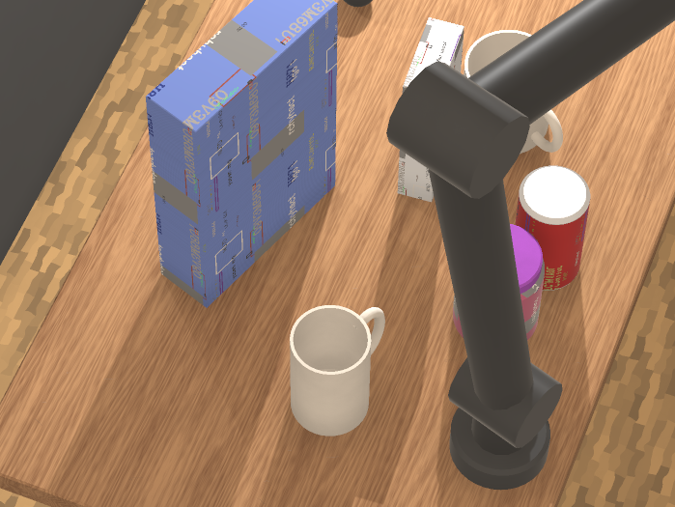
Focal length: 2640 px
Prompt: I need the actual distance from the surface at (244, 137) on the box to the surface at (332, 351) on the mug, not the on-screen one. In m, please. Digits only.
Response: 0.23

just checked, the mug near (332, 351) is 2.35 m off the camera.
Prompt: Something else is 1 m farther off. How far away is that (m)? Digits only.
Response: 3.35

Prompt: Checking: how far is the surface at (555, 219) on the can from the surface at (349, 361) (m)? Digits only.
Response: 0.22

